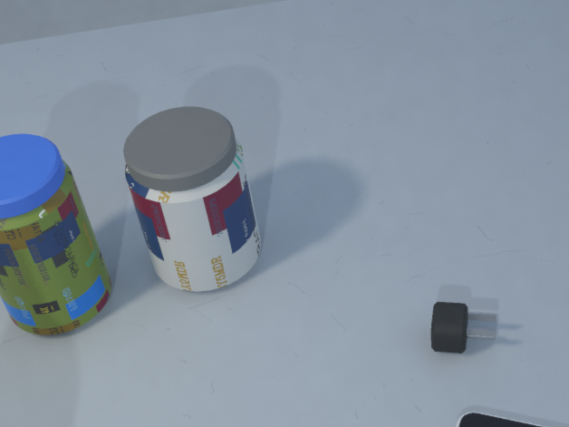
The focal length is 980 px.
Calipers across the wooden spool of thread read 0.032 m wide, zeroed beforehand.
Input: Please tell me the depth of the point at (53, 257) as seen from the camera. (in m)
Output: 0.644 m
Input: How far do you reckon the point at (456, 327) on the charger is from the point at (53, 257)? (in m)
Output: 0.264 m
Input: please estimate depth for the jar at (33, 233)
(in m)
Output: 0.624 m
